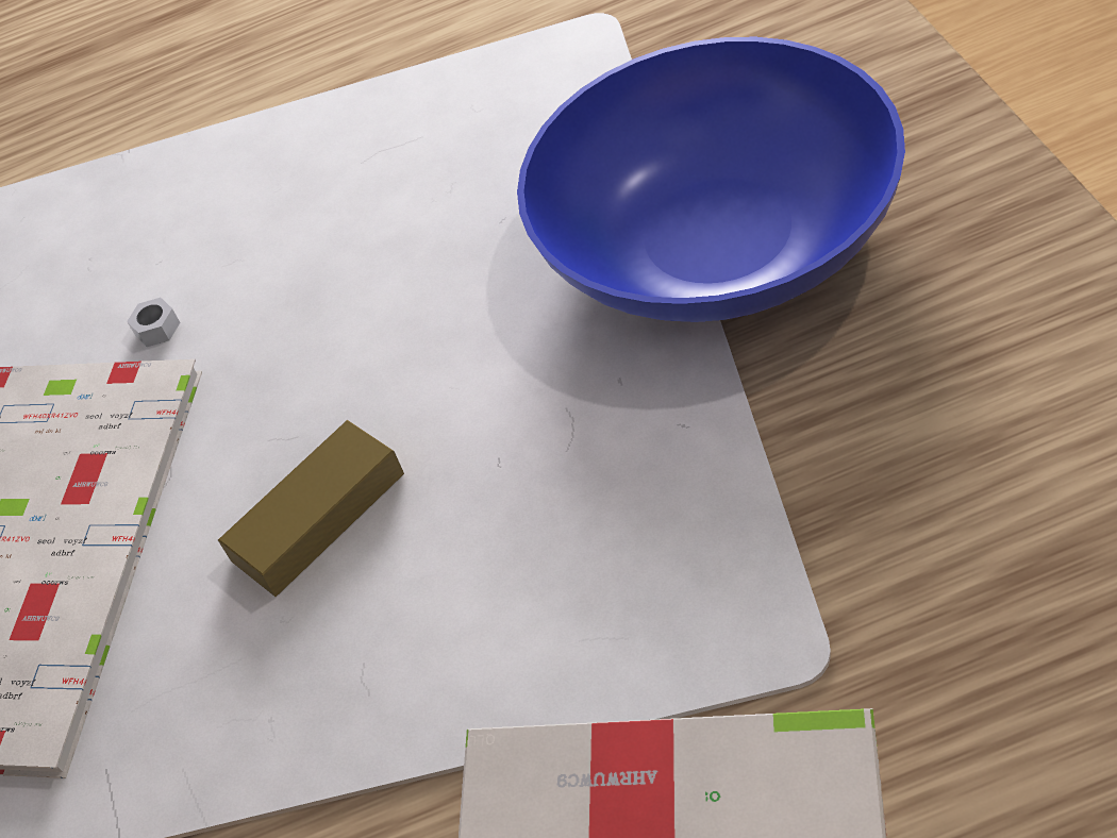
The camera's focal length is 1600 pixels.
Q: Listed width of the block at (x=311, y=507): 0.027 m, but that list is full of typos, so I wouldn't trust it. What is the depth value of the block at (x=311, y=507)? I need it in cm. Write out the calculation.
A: Real size ≈ 3.2 cm
Endpoints: (285, 477), (340, 534)
Size in pixels = √((340 − 285)² + (534 − 477)²) = 79 px
Distance = focal length × real size / size in pixels = 1600 × 3.2 / 79 = 64.8 cm
